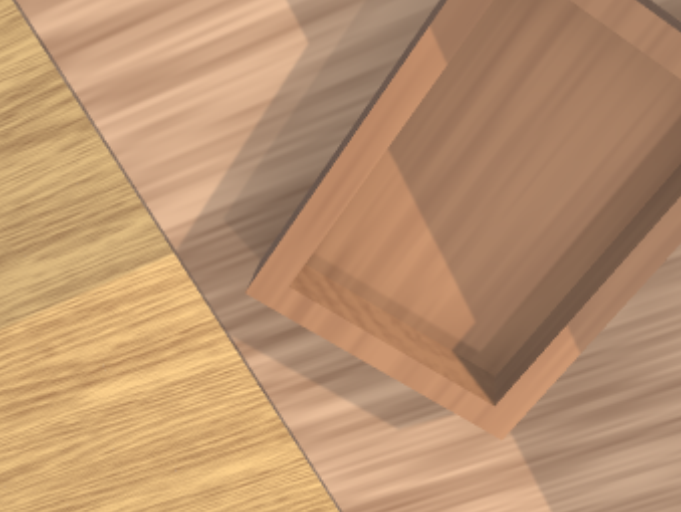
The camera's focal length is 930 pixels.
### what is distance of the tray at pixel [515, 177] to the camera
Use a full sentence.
The tray at pixel [515, 177] is at a depth of 7.7 inches.

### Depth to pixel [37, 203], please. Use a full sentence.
Along the camera's viewing axis, pixel [37, 203] is 42.9 inches out.

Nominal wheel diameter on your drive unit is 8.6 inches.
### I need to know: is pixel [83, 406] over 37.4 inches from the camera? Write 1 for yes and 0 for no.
1

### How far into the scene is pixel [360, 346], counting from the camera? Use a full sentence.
Pixel [360, 346] is at a depth of 8.2 inches.

